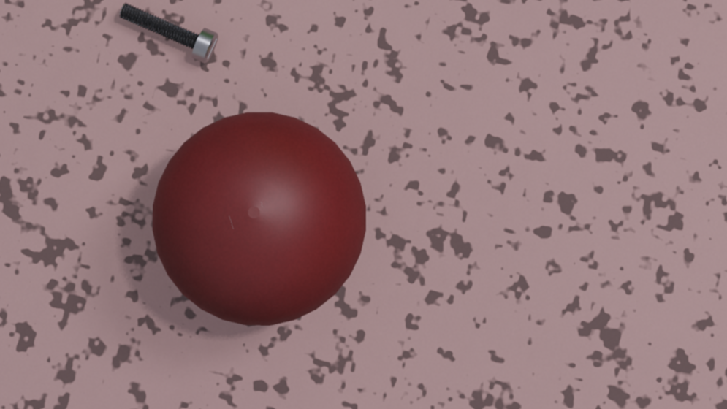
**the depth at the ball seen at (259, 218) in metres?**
About 0.307 m.

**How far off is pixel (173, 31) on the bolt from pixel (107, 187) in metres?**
About 0.049 m.

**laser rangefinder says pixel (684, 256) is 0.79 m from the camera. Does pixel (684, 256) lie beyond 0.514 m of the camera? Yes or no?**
Yes.

